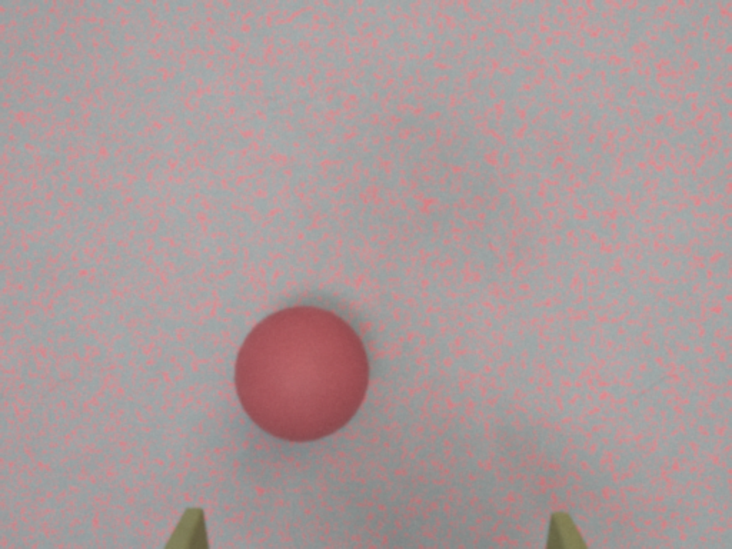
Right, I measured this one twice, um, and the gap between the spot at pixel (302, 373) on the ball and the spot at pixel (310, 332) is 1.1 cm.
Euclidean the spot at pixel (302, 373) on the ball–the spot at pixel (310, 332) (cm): 1.1
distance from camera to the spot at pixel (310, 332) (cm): 13.5
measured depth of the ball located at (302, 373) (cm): 13
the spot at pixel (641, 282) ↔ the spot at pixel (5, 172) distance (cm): 20.7
